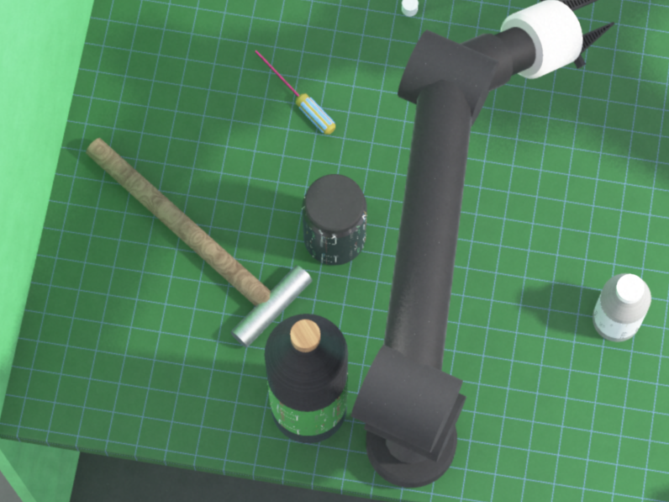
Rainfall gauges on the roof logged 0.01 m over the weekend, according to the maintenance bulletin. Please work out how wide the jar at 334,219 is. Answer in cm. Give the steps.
Distance ≈ 242.4 cm
Edges: (302, 219), (366, 219)
Size in pixels = 366 - 302 = 64 px
Focal length ≈ 2140 px
Real size = distance * size in pixels / focal length = 242.4 * 64 / 2140 = 7.2 cm
